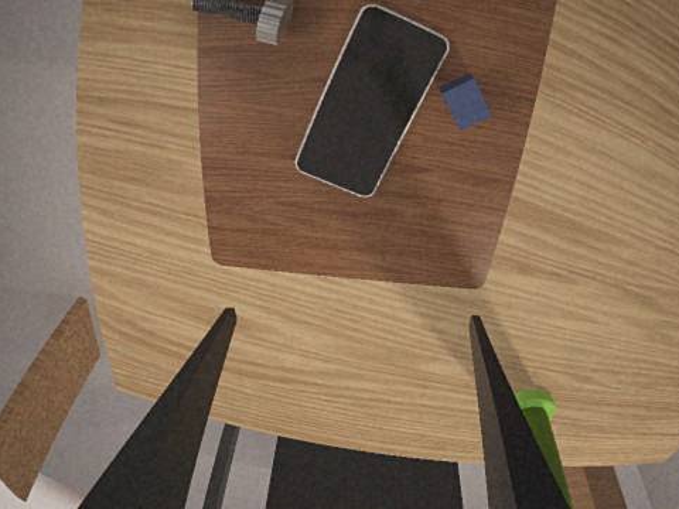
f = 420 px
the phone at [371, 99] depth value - 32.3cm
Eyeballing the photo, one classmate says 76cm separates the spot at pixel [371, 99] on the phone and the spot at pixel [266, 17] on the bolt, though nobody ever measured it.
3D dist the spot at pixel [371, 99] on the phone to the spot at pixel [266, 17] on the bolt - 10.8cm
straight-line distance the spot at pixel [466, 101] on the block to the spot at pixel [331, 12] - 12.8cm
